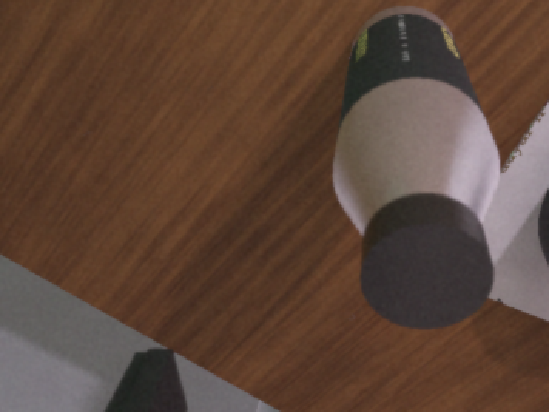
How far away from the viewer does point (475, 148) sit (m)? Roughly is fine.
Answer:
0.14
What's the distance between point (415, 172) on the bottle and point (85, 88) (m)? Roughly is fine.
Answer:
0.2
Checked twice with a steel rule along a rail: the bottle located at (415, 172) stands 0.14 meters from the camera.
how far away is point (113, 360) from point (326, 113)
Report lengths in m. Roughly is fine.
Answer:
0.49
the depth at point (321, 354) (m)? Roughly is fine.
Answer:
0.37
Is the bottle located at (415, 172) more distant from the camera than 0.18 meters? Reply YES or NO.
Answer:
NO
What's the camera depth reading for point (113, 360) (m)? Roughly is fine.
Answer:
0.68
